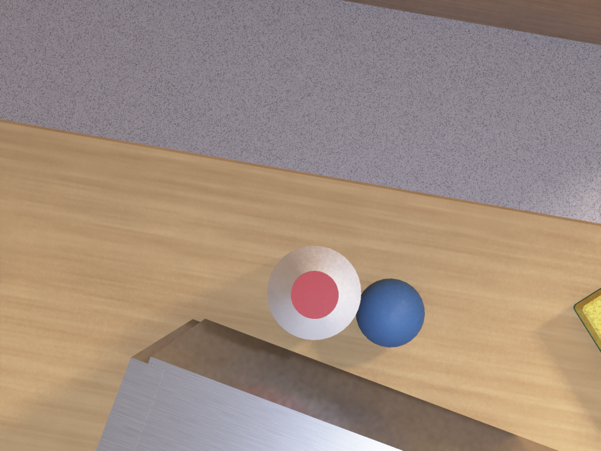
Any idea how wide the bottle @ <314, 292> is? ~6.2 centimetres
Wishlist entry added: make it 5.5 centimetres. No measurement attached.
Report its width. ~6.2 centimetres
